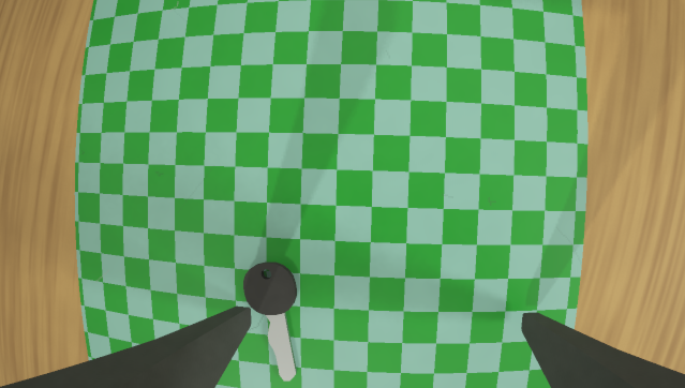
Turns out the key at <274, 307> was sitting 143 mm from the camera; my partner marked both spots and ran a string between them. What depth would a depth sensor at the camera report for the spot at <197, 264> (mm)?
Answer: 148
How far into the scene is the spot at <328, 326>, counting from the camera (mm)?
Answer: 144
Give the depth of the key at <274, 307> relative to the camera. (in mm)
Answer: 143
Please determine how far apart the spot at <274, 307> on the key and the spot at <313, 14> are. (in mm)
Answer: 101
